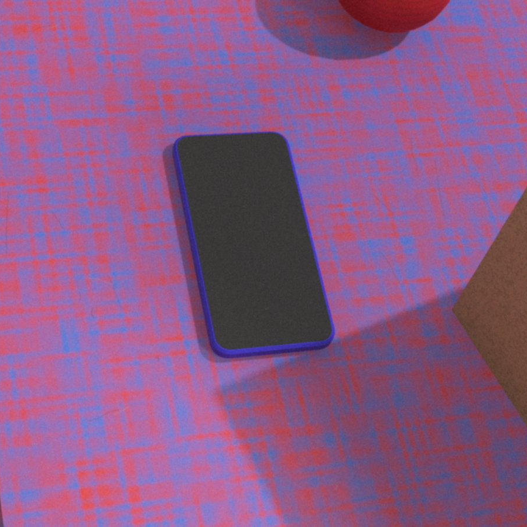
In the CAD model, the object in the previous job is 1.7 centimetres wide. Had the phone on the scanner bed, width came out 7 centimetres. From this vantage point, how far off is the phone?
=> 75.7 centimetres
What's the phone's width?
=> 7 centimetres
